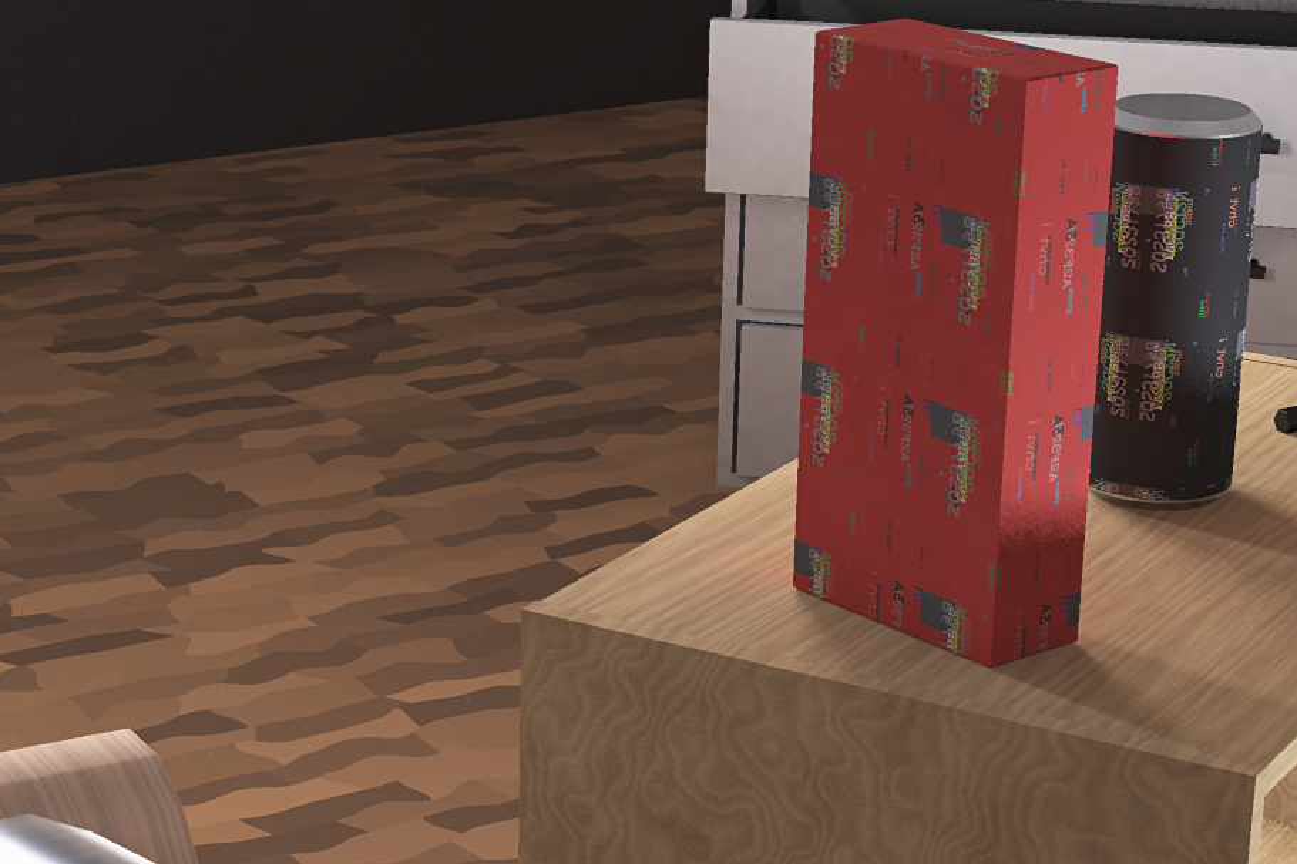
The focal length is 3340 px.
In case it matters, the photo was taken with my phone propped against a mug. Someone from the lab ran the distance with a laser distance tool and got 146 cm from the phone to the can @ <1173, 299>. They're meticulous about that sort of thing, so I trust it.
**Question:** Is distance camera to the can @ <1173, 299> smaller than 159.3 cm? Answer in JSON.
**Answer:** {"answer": true}

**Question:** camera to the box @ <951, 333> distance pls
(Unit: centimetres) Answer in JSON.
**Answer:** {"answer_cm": 129.1}

